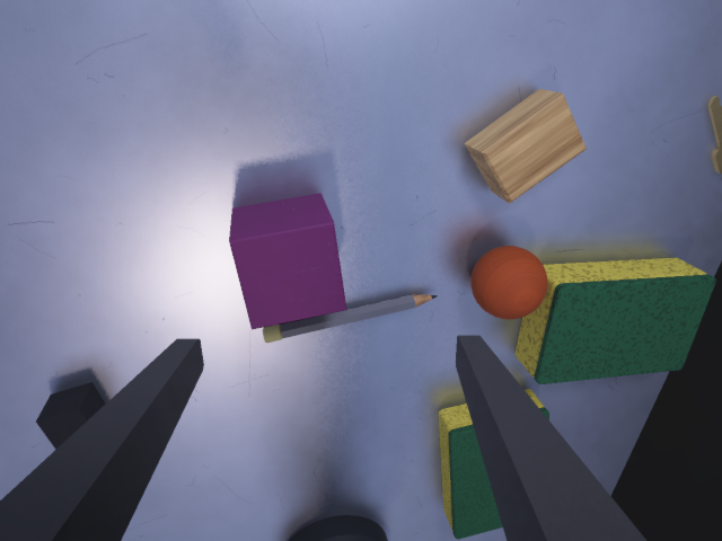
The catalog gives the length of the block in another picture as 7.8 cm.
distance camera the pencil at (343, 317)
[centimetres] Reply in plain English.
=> In camera coordinates, the pencil at (343, 317) has a depth of 30.1 cm.
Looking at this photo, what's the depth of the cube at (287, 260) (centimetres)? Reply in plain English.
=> In camera coordinates, the cube at (287, 260) has a depth of 23.4 cm.
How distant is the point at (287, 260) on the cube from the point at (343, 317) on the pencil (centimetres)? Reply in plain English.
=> The straight-line distance between the point at (343, 317) on the pencil and the point at (287, 260) on the cube is 7.8 cm.
